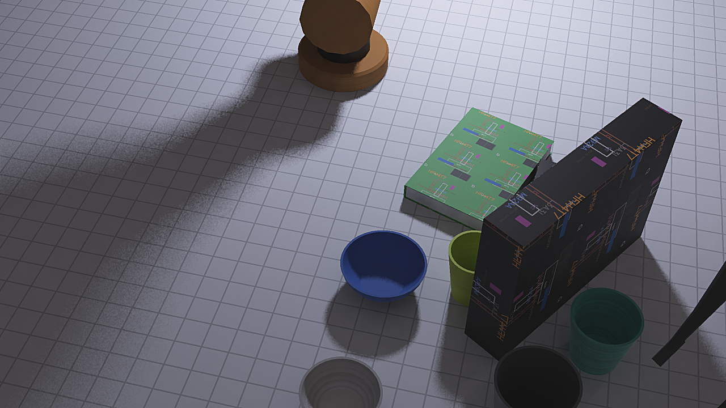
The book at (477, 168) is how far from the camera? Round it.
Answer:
~127 centimetres
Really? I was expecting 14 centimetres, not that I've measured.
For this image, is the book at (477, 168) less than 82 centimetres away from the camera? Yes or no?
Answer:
no
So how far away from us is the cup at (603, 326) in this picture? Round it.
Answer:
~110 centimetres
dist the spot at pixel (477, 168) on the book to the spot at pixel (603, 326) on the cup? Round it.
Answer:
~29 centimetres
